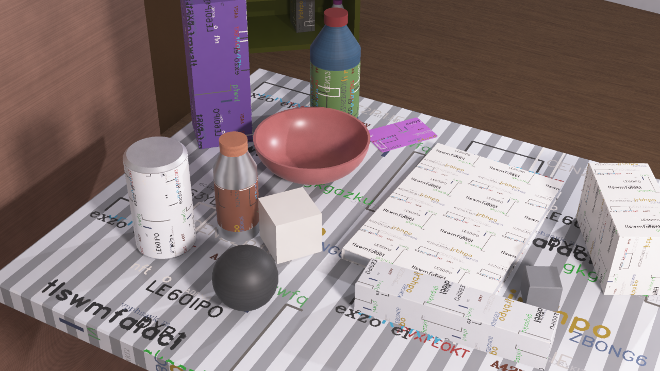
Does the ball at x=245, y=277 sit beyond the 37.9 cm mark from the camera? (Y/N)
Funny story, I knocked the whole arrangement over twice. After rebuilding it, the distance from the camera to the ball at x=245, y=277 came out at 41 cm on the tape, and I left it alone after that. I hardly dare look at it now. Y.
